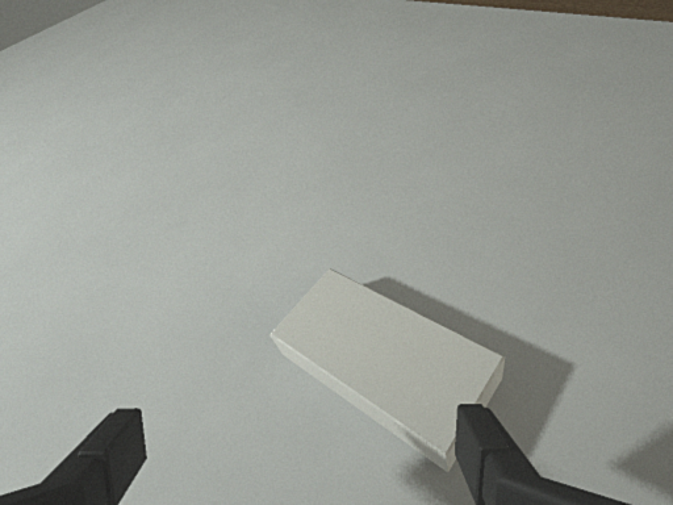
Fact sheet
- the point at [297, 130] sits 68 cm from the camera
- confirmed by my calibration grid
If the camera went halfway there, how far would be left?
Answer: 34 cm
